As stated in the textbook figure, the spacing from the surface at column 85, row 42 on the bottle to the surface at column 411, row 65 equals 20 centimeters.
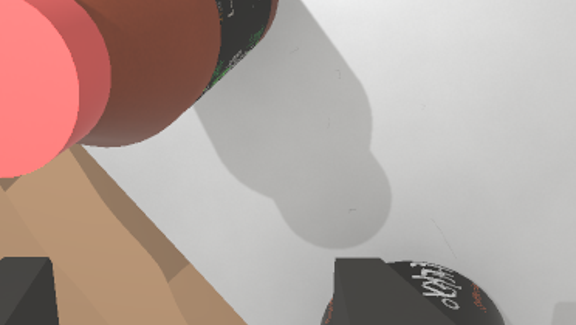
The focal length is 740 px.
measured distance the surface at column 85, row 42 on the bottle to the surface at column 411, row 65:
20 centimeters
